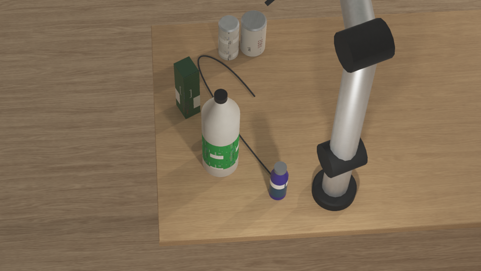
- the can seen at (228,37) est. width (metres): 0.05
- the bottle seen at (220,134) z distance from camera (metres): 2.24
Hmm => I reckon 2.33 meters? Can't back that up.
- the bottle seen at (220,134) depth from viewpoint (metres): 2.24
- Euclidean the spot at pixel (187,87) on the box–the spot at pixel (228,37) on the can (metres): 0.2
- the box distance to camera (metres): 2.38
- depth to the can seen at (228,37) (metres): 2.5
